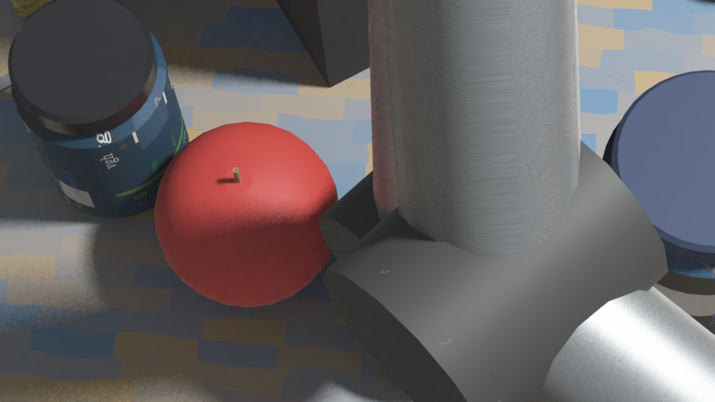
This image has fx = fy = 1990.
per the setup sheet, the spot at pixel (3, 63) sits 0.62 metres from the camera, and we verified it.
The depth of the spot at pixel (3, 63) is 0.62 metres.
